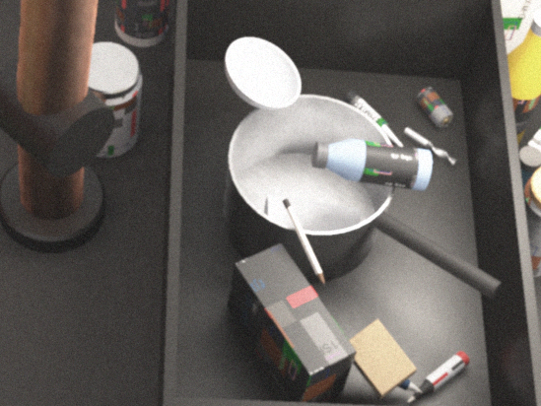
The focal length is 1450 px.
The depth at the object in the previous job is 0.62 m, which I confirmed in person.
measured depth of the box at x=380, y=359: 1.61 m
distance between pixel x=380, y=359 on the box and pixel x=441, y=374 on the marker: 0.1 m
